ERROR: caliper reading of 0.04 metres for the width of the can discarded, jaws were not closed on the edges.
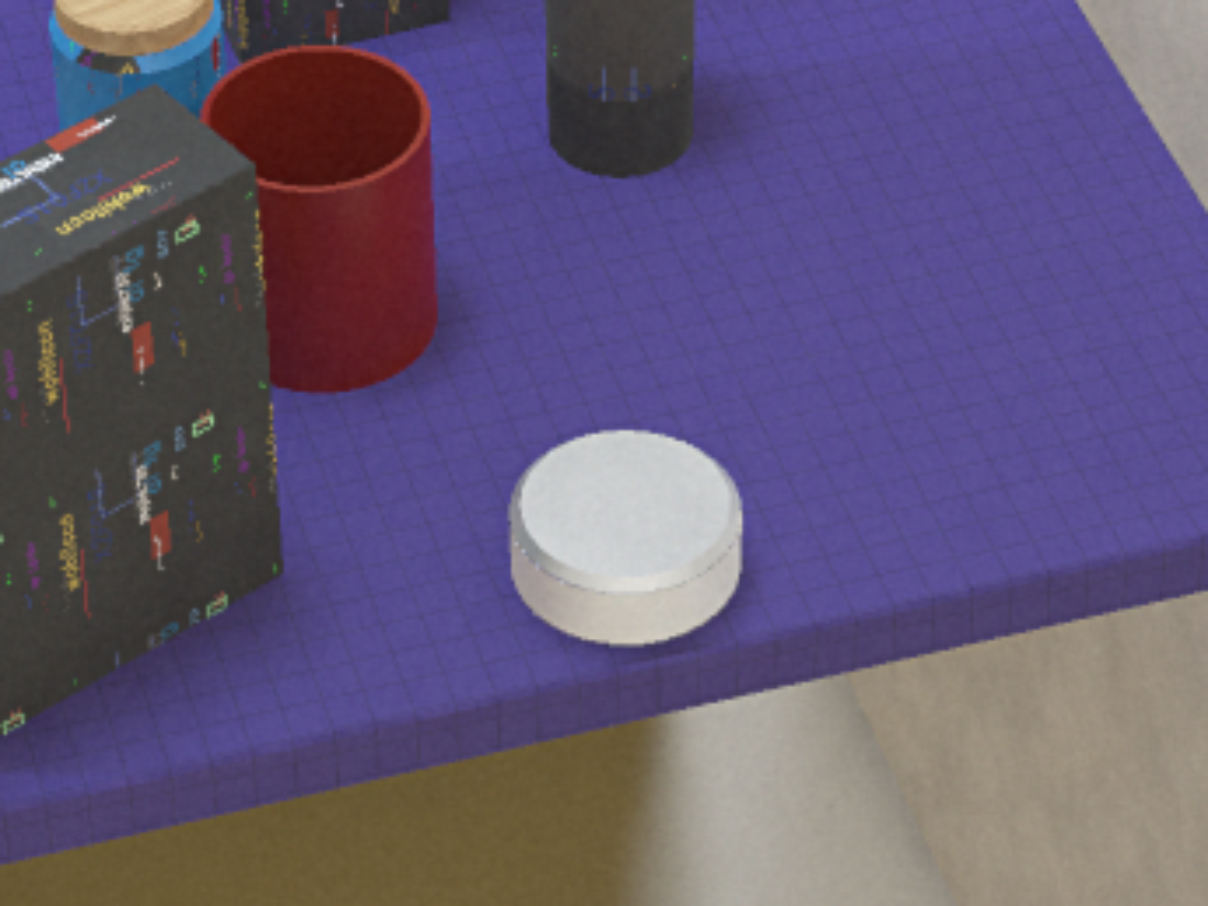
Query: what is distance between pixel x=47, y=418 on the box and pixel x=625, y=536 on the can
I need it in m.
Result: about 0.23 metres
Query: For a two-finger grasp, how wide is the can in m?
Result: about 0.08 metres
